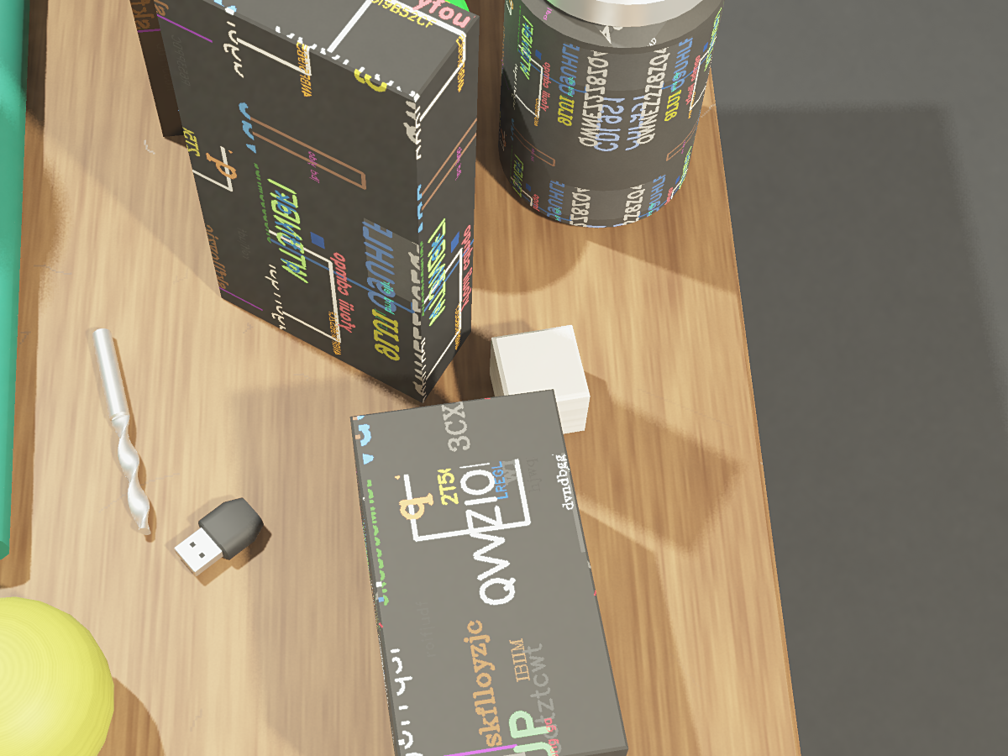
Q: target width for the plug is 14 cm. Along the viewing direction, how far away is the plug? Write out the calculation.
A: Physical size: about 1.8 cm
Edge pixels: (204, 516), (233, 556)
Size in the image = sqrt((233 - 204)^2 + (556 - 516)^2) = 49 px
Focal length: about 1680 px
Distance = focal length * physical size / size in the image = 1680 * 1.8 / 49 = 61.7 cm
